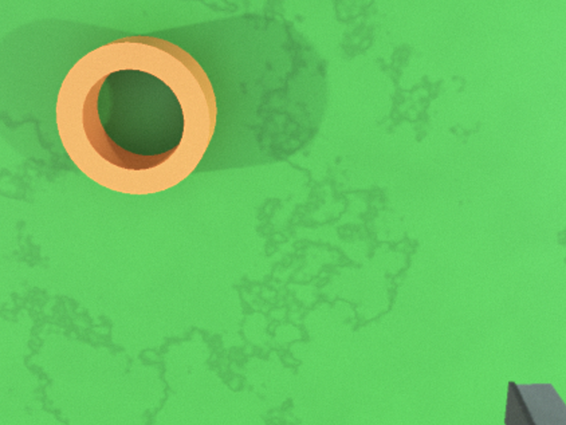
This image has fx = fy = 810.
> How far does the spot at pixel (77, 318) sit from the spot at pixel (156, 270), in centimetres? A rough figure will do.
4cm
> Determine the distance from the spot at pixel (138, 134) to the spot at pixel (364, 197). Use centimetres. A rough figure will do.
8cm
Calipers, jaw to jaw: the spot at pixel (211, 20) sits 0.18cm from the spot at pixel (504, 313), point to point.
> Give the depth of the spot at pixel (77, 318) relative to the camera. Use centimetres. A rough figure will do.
30cm
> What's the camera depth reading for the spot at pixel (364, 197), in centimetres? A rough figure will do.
28cm
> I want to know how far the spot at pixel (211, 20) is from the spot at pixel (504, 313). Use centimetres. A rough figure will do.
About 15cm, going by the photo. Is 0.18cm a typo?
